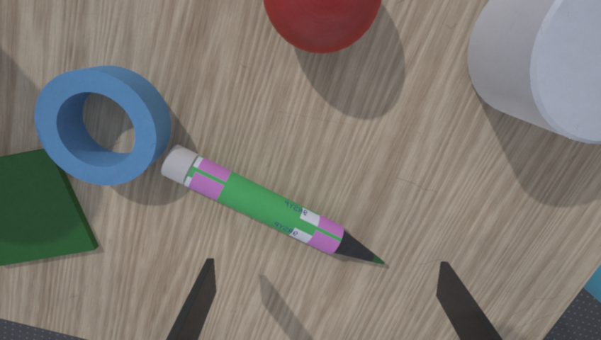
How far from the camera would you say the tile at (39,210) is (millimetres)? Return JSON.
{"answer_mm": 178}
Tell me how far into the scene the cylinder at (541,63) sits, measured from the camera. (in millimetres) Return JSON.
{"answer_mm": 111}
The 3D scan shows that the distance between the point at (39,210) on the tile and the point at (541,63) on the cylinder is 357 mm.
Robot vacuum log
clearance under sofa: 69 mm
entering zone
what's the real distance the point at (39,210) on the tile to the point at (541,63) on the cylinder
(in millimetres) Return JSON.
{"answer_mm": 357}
